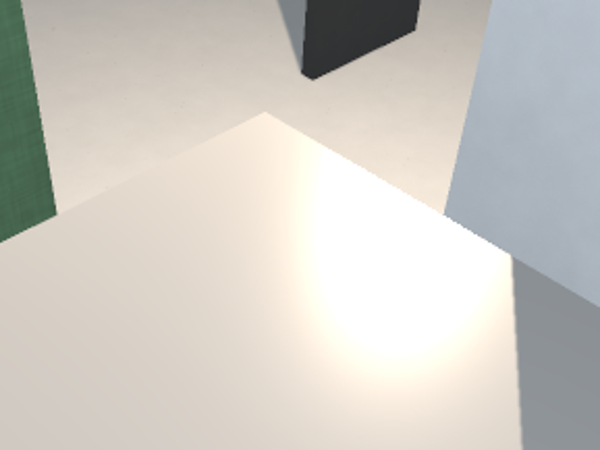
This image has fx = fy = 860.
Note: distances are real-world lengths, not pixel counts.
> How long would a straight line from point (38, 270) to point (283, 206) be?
12.1 centimeters
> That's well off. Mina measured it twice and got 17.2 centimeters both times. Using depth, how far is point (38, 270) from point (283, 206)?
17.2 centimeters
